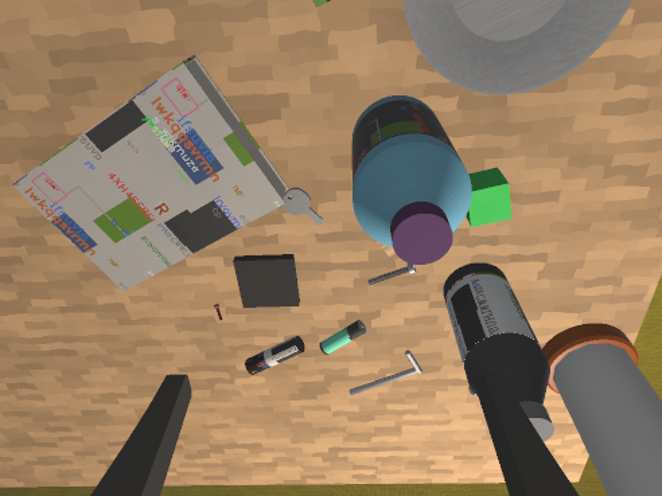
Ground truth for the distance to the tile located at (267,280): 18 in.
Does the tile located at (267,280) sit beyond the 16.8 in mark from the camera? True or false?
True.

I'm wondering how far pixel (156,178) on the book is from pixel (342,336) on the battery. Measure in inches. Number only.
9.8

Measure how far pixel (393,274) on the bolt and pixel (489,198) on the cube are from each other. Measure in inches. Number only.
4.9

